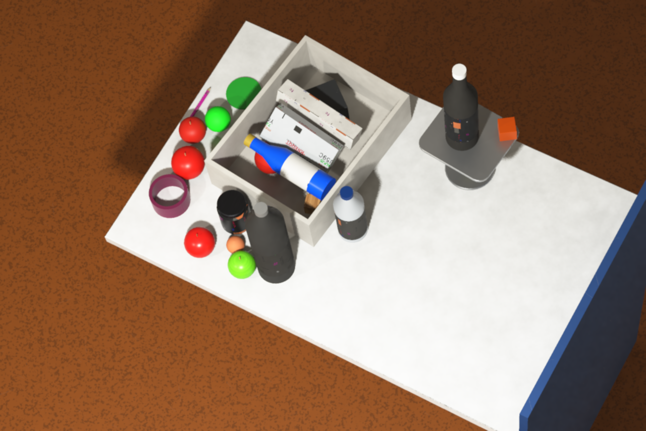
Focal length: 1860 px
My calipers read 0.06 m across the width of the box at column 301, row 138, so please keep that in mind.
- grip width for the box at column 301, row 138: 0.06 m
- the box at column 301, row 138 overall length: 0.14 m
